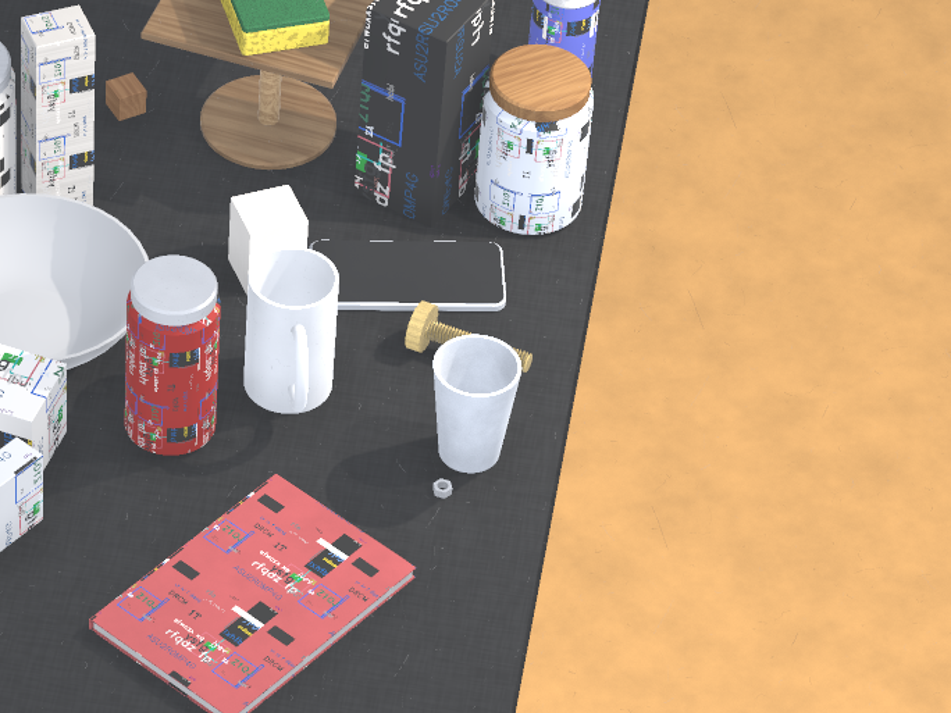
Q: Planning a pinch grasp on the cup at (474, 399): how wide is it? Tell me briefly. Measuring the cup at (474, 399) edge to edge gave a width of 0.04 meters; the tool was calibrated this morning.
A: The cup at (474, 399) measures 0.04 meters across.
